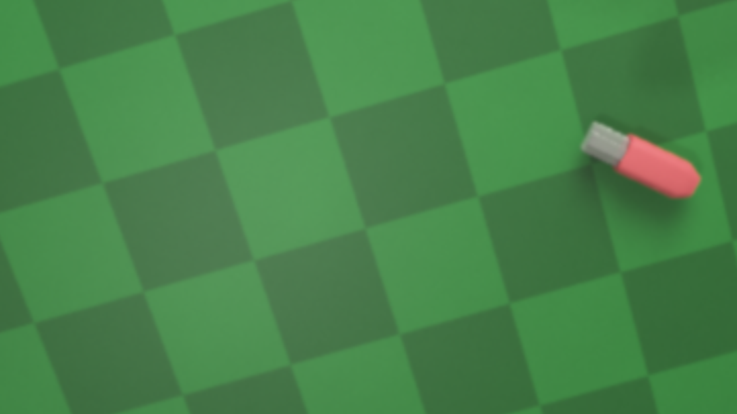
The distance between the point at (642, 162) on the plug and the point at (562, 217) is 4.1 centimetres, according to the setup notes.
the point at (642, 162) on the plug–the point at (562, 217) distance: 4.1 centimetres
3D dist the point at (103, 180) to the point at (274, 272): 7.7 centimetres
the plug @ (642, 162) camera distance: 32.1 centimetres
